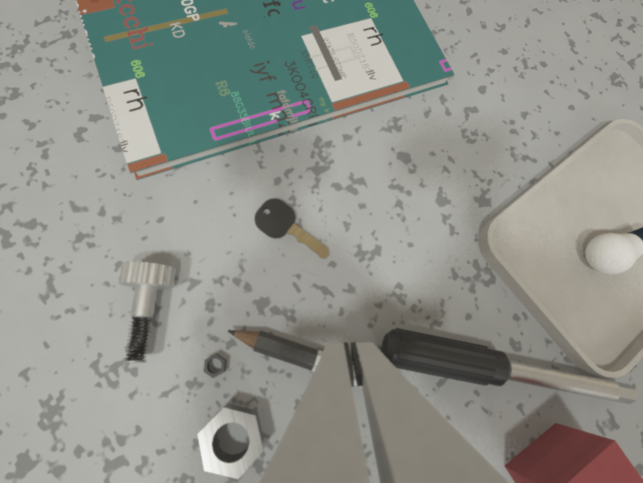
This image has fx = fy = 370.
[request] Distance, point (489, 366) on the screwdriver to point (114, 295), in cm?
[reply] 18.7 cm
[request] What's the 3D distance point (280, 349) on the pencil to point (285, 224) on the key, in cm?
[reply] 6.5 cm
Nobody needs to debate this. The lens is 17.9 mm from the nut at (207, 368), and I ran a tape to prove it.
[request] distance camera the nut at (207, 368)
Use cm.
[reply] 17.9 mm can't be right. It looks like about 17.9 cm.
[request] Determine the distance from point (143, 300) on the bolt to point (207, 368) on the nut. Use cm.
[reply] 4.4 cm
